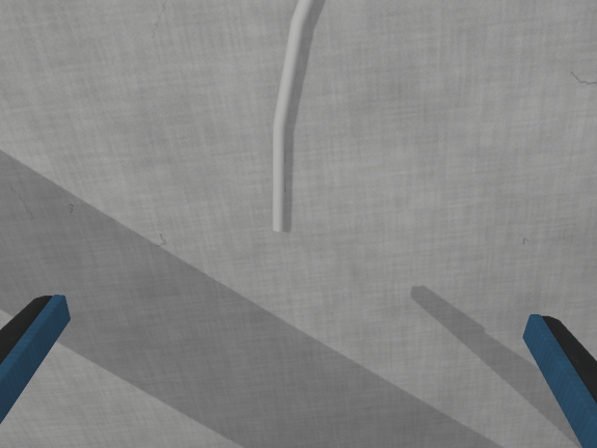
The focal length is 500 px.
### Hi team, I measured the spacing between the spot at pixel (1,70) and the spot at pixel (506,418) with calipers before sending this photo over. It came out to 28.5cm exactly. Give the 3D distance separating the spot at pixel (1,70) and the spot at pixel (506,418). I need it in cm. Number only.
28.5

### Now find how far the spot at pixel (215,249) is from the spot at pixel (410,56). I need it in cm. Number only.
11

